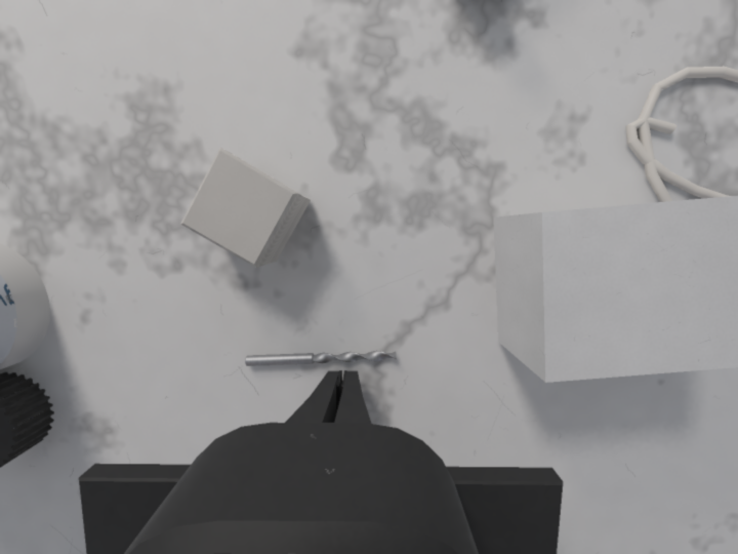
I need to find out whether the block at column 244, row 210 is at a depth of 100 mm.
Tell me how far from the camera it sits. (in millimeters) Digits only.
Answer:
122
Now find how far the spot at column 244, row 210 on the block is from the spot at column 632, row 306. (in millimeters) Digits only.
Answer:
131
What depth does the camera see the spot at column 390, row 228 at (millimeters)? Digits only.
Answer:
153
